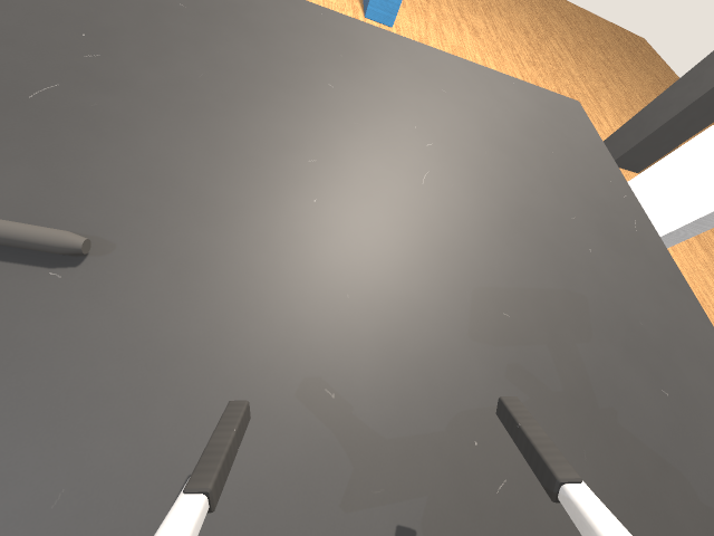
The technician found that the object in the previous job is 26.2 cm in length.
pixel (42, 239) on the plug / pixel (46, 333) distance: 3.5 cm.
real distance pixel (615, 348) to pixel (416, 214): 15.3 cm.
